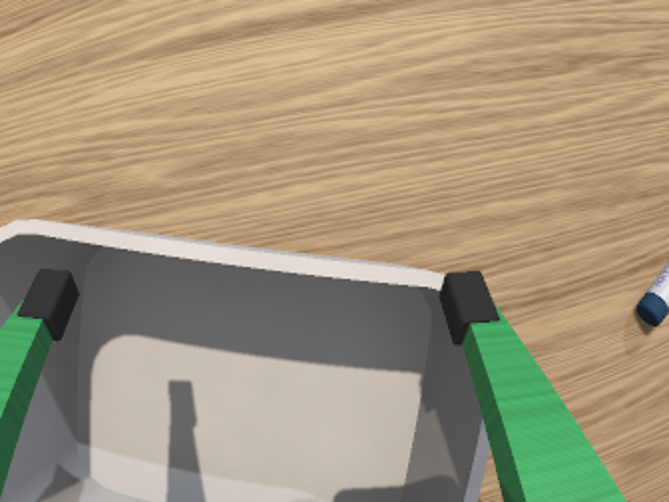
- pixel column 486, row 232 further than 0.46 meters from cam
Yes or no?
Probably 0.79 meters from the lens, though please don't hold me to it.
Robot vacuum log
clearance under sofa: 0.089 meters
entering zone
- No
